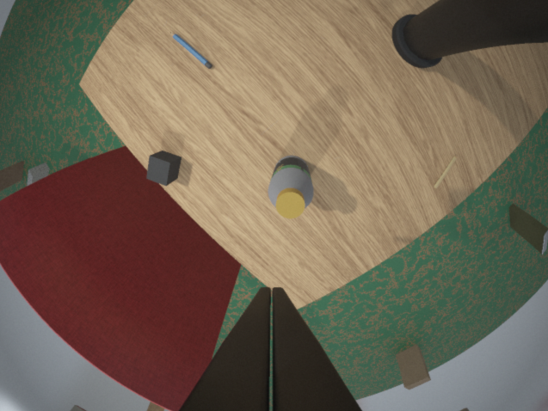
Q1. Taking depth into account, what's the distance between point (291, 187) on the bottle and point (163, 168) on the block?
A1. 0.207 metres.

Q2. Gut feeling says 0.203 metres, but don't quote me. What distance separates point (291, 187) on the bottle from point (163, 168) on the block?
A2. 0.207 metres.

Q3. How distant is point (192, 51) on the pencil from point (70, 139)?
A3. 1.989 metres.

